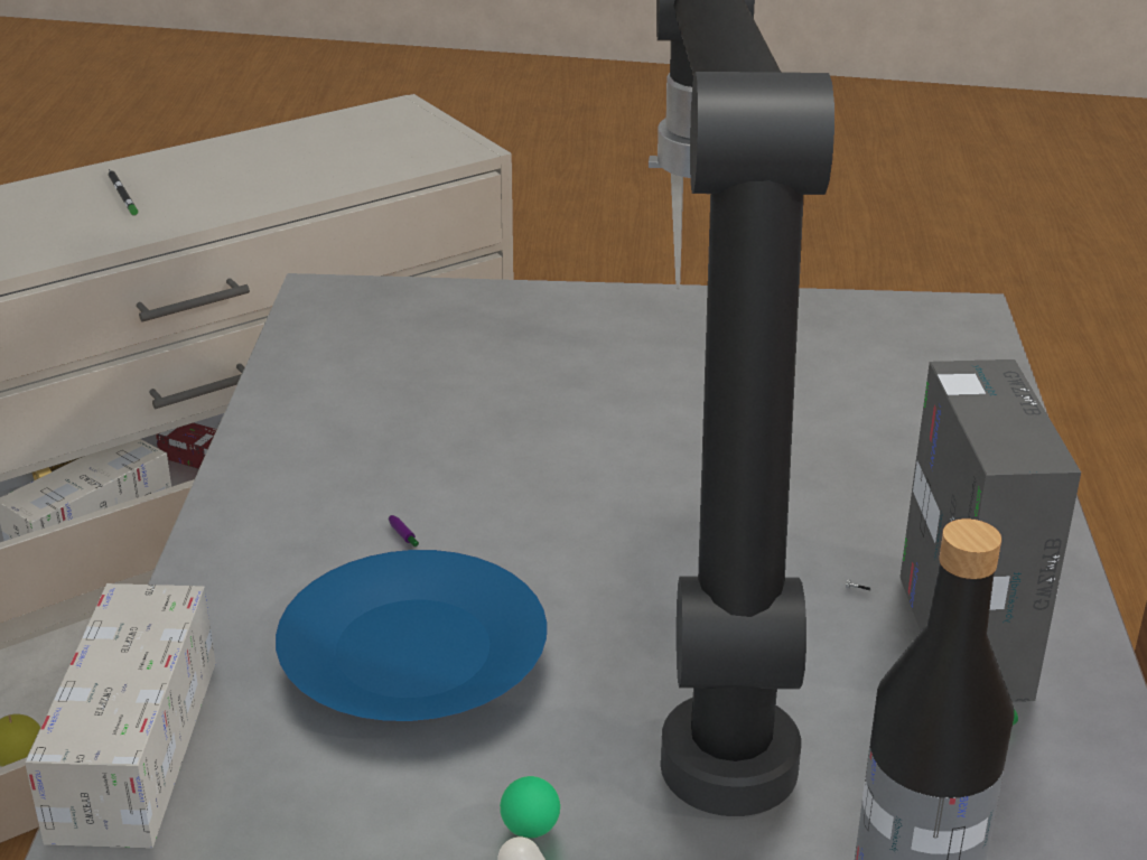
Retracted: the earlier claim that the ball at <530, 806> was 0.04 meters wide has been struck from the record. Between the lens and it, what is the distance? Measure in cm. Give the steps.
Actual size ≈ 3.9 cm
Endpoints: (500, 807), (559, 807)
Size in the image = 559 − 500 = 59 px
Focal length ≈ 1650 px
Distance = focal length × actual size / size in the image = 1650 × 3.9 / 59 = 109.1 cm
